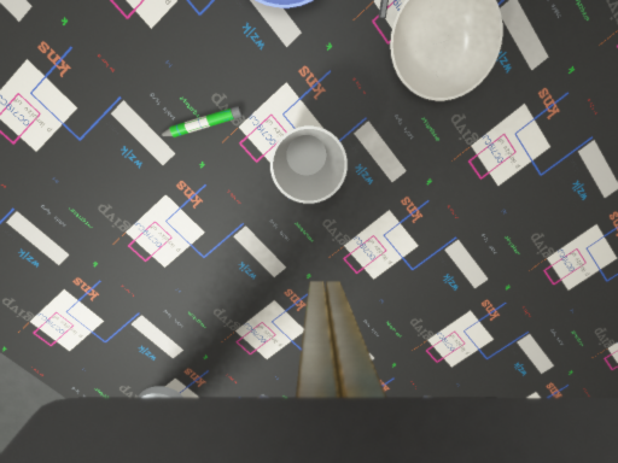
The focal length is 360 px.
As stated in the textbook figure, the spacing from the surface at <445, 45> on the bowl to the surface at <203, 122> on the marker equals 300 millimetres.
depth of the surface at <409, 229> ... 495 millimetres
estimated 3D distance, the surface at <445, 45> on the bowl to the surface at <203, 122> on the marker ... 300 millimetres
